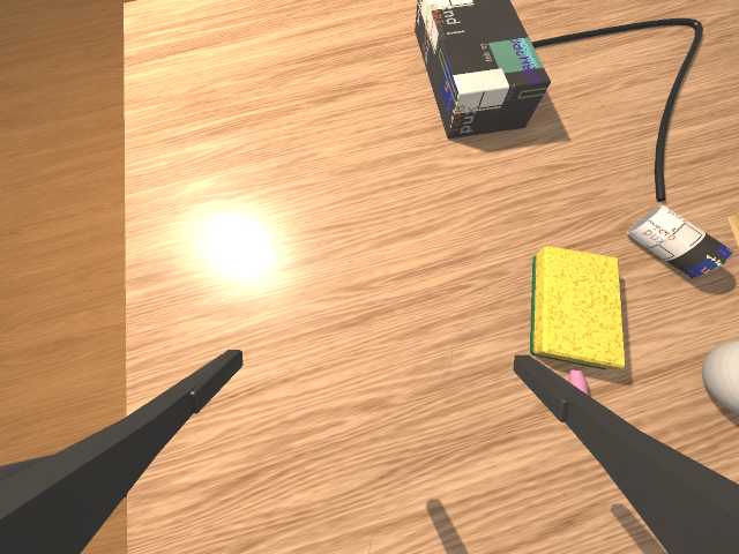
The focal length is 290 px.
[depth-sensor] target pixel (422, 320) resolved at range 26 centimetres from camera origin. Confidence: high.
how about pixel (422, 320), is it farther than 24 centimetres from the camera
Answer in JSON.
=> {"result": true}
